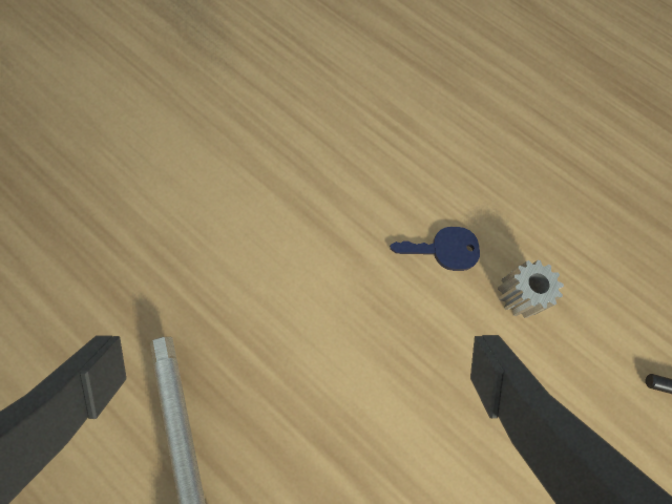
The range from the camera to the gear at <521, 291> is 212 millimeters.
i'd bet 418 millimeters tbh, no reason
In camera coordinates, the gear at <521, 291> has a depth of 212 millimeters.
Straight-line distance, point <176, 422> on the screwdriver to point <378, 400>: 86 millimeters.
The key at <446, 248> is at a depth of 234 millimeters.
